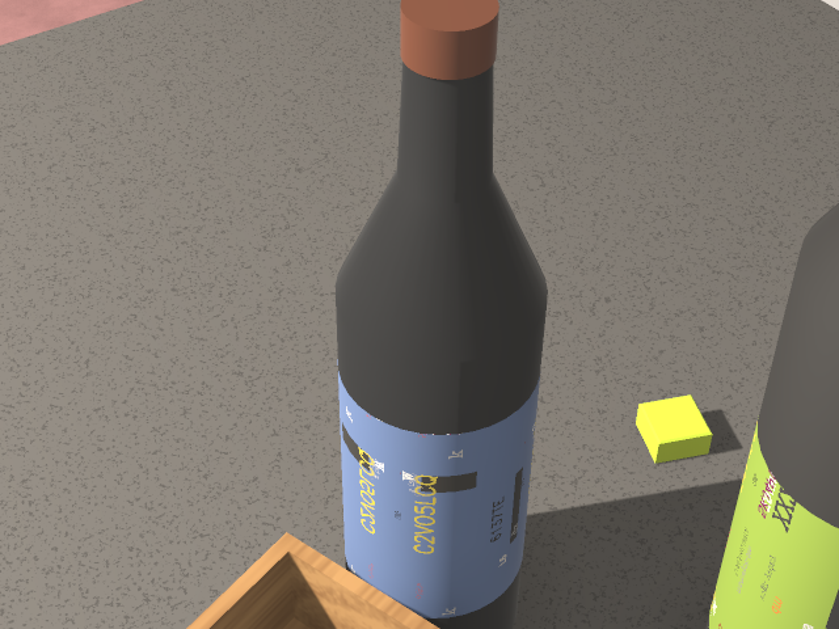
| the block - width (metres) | 0.032 |
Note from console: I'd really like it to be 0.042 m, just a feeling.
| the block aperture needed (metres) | 0.032 |
